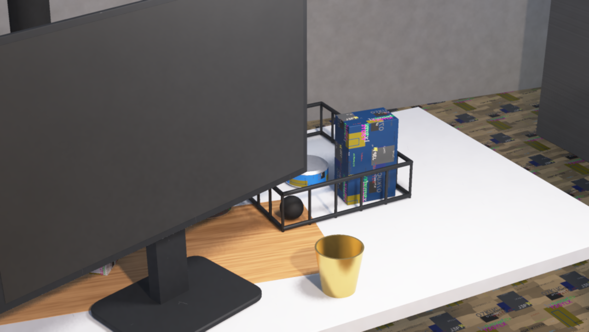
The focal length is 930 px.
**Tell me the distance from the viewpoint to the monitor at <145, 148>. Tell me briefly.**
The depth of the monitor at <145, 148> is 1262 mm.

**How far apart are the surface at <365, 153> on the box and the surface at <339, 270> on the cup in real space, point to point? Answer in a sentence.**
In the real scene, the surface at <365, 153> on the box and the surface at <339, 270> on the cup are separated by 329 mm, point to point.

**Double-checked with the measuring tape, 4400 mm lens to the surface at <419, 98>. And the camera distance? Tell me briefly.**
The scene depth at the surface at <419, 98> is 4400 mm.

